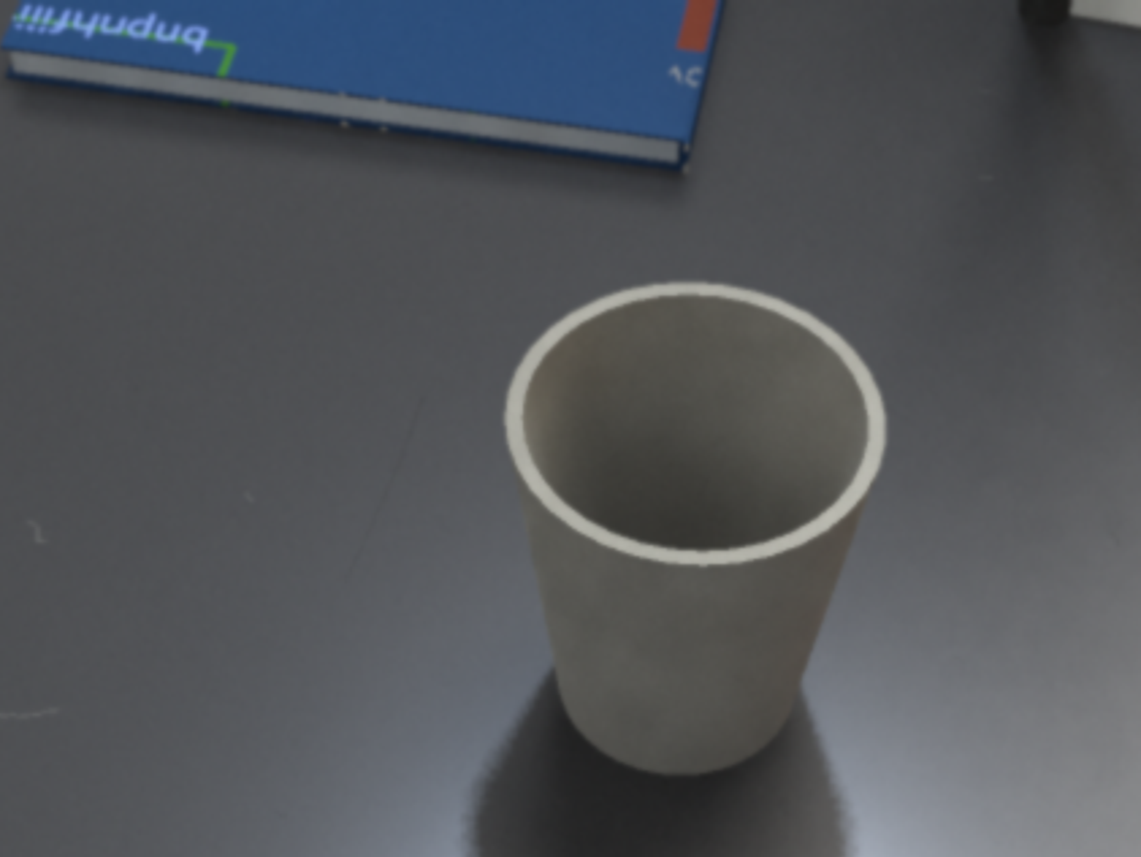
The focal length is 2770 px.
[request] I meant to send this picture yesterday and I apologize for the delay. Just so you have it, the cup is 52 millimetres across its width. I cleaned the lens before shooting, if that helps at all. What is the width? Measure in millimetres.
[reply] 52 millimetres.
